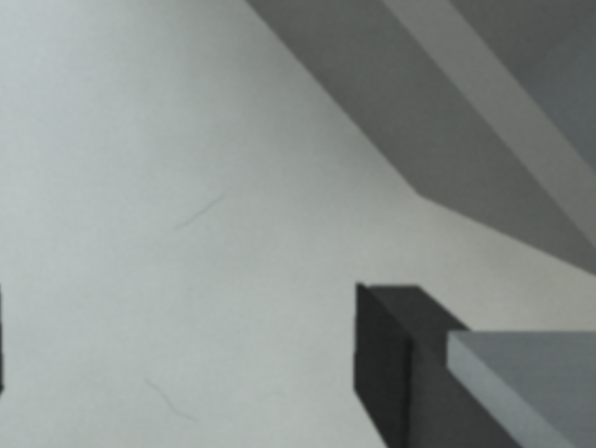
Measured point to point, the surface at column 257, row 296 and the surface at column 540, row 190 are 10.5 cm apart.
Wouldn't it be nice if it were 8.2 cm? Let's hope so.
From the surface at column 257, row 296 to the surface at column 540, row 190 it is 10.5 cm.
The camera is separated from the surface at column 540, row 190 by 11.2 cm.
